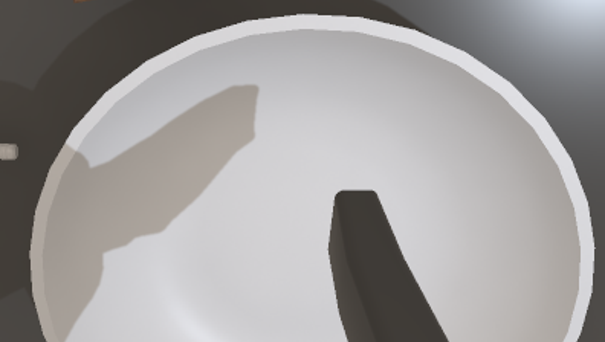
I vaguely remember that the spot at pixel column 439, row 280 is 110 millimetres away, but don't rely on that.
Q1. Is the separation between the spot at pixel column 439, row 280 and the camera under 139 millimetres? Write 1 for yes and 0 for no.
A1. 0

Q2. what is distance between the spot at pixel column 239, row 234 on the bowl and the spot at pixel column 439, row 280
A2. 55 millimetres

